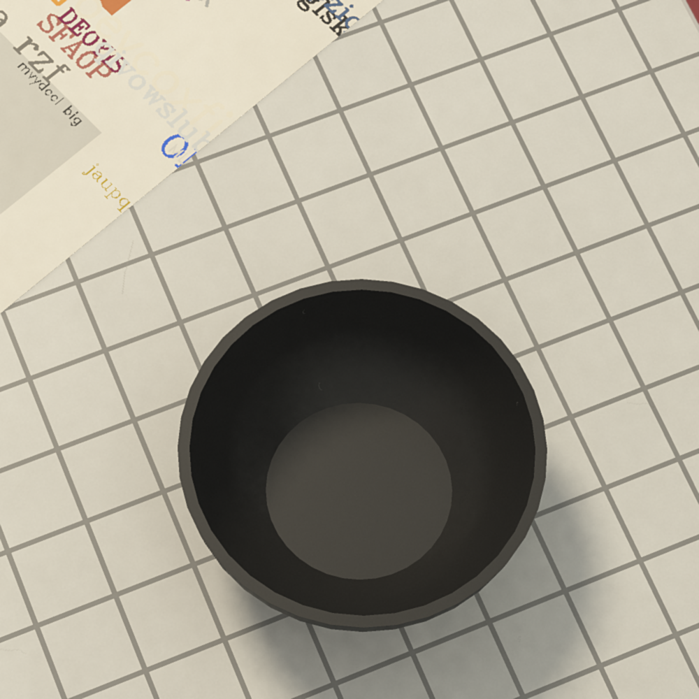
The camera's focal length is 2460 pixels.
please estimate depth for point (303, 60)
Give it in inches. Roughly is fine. 28 inches
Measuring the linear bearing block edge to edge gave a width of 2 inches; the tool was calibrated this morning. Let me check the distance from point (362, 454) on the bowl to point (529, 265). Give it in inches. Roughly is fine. 3 inches
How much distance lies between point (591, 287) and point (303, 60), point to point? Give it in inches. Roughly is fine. 4 inches
